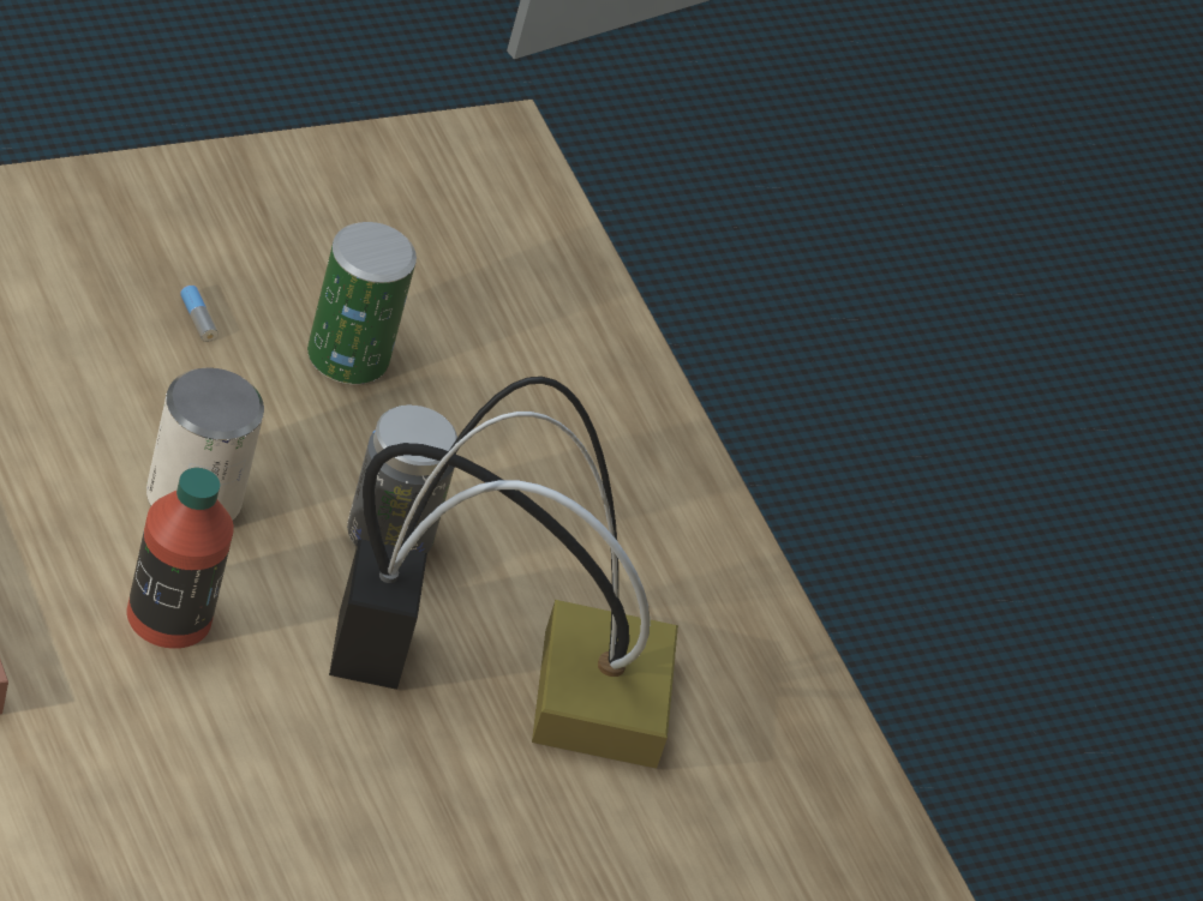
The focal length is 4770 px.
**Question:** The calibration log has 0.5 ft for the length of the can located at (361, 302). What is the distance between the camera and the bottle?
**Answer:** 13.1 ft

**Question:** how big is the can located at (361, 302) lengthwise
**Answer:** 0.5 ft

